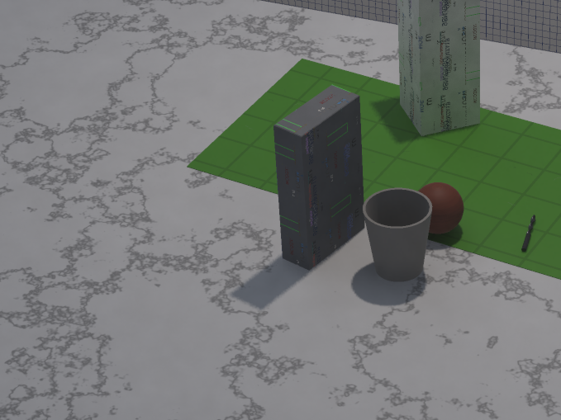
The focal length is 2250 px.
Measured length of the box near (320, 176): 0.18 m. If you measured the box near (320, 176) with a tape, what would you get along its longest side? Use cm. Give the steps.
True span ≈ 18.0 cm, as given
There's nothing to calculate: the length is 18.0 cm.
